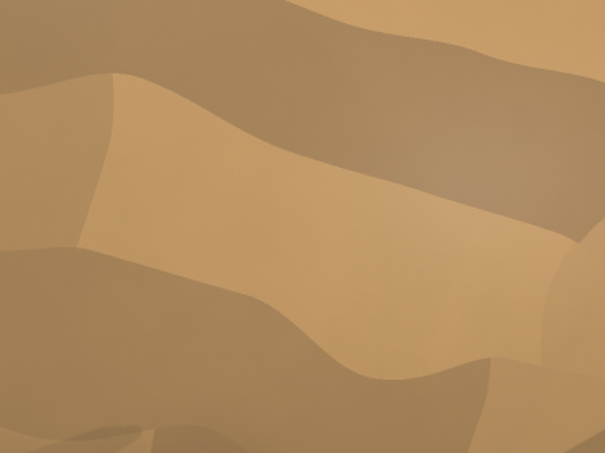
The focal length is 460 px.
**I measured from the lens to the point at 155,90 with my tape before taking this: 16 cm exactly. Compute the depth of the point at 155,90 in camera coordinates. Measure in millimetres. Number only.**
160

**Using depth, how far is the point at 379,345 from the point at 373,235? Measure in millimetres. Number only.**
46

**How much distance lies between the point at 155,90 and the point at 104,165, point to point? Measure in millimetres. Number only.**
32

